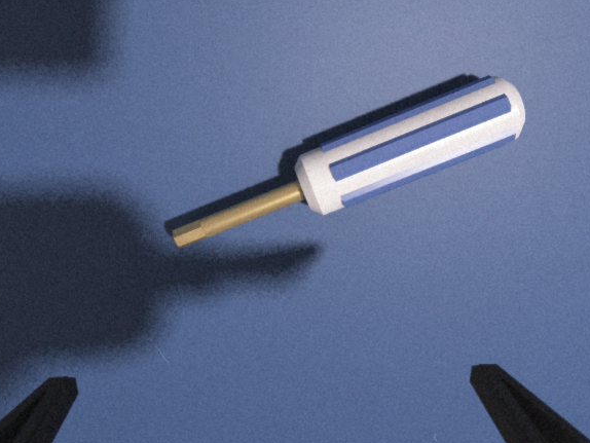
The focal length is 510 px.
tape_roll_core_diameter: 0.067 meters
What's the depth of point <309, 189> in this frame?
0.152 meters

